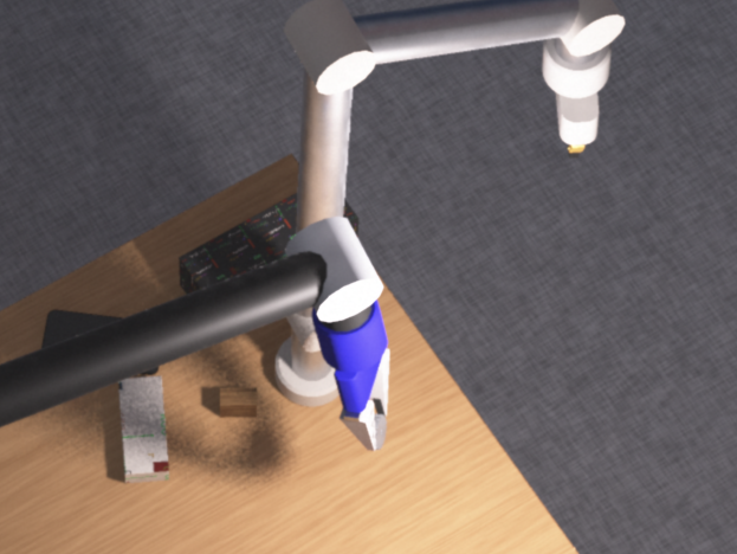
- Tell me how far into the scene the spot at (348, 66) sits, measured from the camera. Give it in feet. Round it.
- about 10 ft
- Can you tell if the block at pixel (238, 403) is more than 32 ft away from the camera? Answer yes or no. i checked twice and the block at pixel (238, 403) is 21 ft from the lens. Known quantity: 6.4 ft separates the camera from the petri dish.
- no
